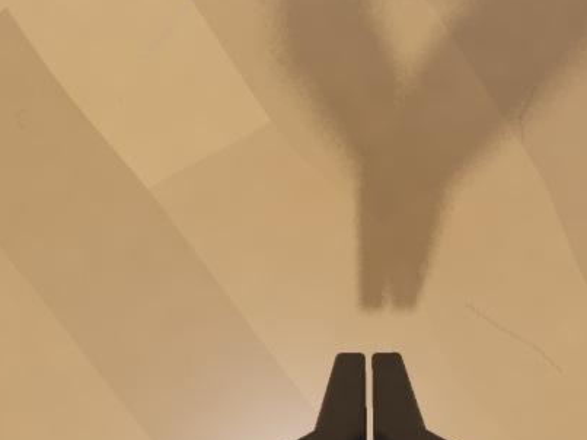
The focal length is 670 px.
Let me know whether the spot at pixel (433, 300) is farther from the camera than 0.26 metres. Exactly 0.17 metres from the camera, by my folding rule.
no
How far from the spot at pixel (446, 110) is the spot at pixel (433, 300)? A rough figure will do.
0.05 metres
